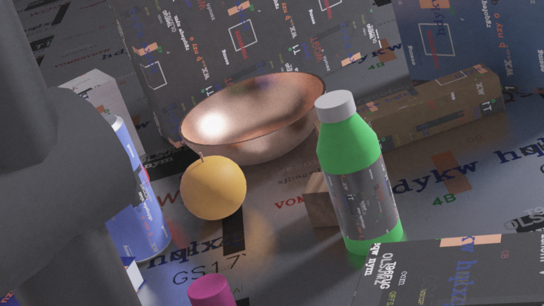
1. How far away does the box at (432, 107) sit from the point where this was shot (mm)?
847
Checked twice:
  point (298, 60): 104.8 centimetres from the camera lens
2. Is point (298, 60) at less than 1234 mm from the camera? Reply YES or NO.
YES
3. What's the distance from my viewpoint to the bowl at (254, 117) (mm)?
993
